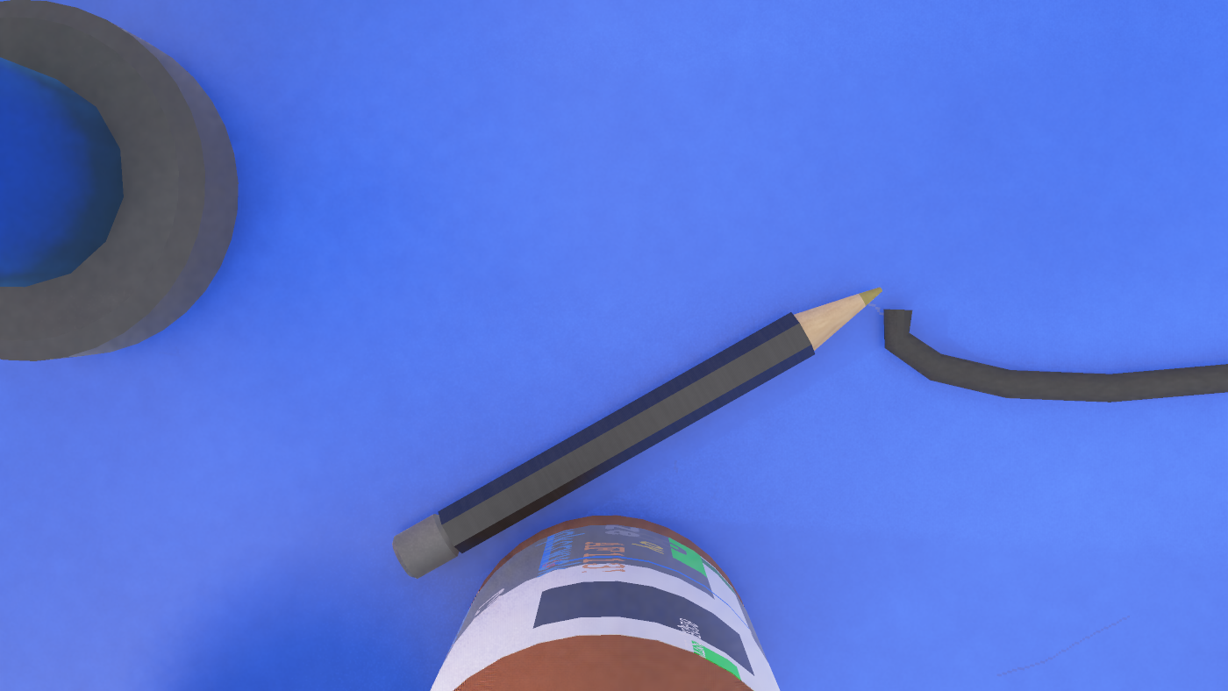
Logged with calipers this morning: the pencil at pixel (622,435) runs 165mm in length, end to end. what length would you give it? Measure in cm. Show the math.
True span = 16.5 cm (your figure)
No estimate is needed, so the answer is 16.5 cm.
